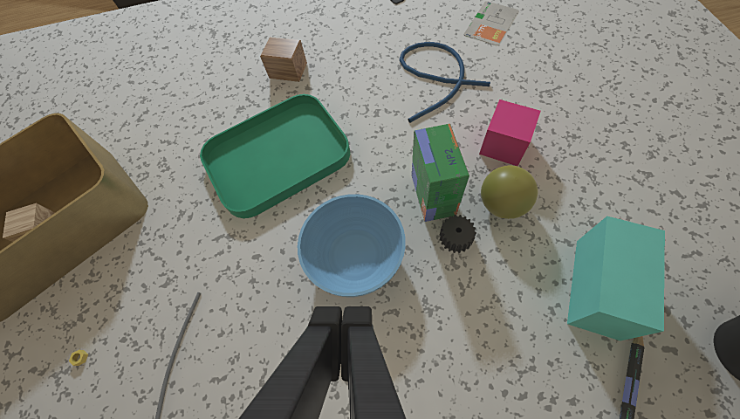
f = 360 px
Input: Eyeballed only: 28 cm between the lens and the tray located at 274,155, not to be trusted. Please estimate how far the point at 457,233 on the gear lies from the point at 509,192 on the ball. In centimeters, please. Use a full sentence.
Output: The 3D distance between the point at 457,233 on the gear and the point at 509,192 on the ball comes to 6.5 cm.
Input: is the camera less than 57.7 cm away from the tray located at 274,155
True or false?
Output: True.
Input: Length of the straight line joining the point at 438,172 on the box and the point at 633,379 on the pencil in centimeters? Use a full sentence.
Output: The vector from the point at 438,172 on the box to the point at 633,379 on the pencil has a length of 24.8 cm.
